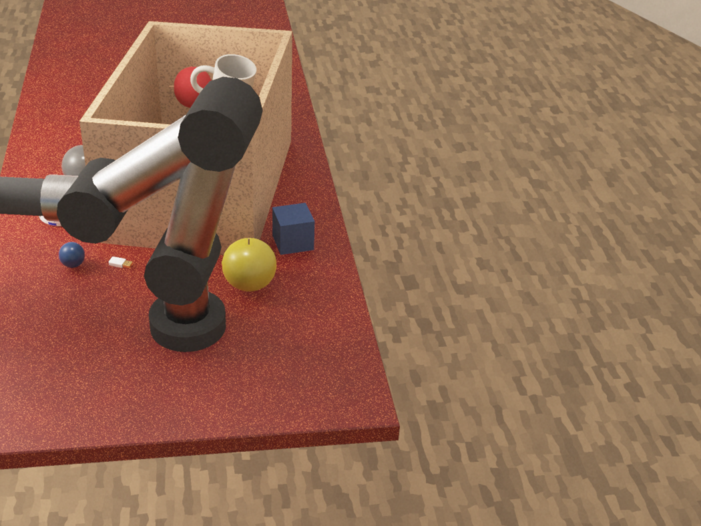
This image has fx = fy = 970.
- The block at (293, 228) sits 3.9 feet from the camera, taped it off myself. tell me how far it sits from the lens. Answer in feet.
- 3.9 feet
